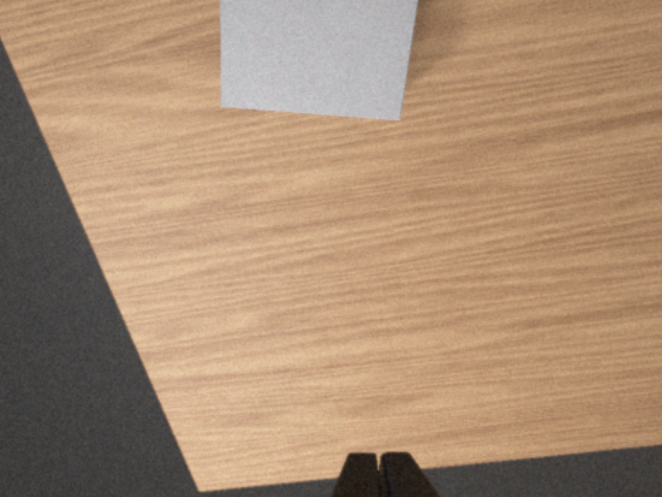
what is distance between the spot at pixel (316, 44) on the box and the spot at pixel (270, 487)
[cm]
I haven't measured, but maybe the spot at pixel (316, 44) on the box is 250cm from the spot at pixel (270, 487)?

199

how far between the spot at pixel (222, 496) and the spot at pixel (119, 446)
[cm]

42

